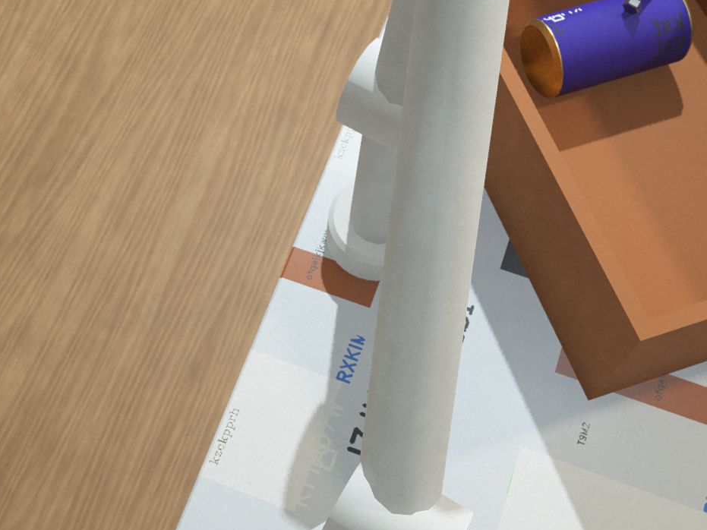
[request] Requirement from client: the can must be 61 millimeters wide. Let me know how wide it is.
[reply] 64 millimeters
